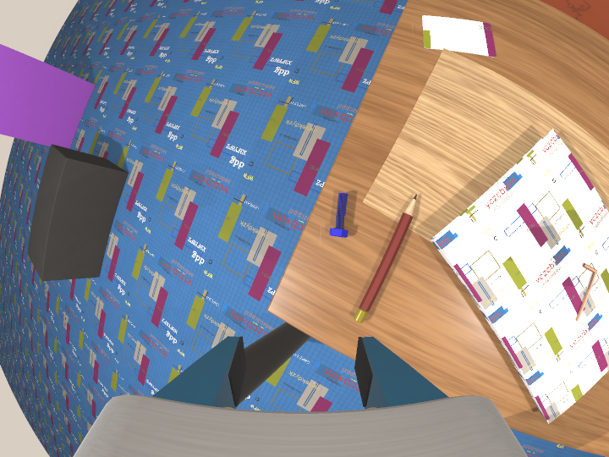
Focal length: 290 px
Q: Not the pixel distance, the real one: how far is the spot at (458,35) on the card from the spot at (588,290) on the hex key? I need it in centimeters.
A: 30 centimeters
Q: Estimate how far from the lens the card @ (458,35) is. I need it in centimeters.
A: 24.8 centimeters
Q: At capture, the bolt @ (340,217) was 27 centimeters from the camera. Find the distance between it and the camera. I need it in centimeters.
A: 27 centimeters
